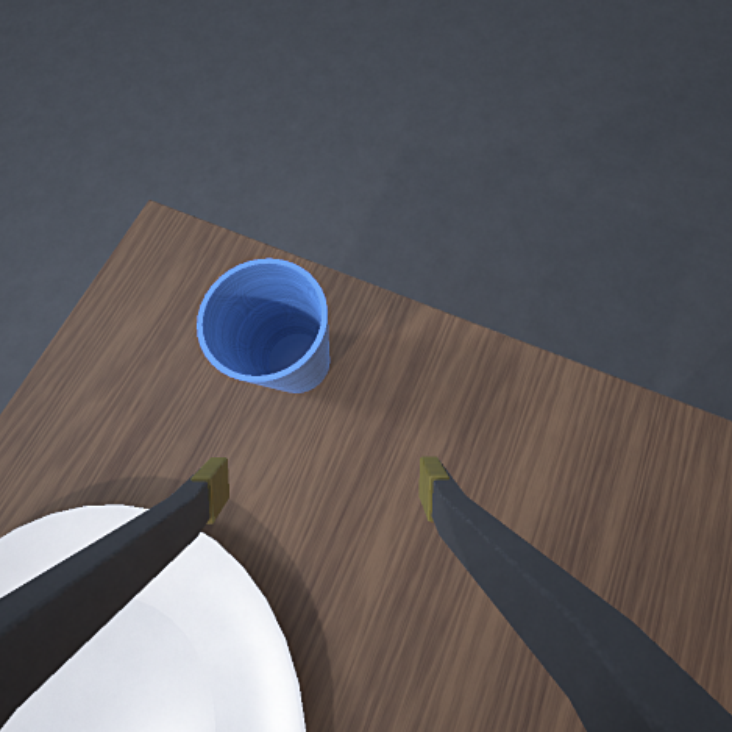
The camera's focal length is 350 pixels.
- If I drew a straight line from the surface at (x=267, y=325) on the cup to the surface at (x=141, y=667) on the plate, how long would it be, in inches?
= 8.9
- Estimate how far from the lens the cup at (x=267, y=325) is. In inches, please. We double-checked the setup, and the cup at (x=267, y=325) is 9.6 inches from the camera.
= 9.6
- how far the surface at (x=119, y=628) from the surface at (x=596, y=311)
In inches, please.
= 41.6
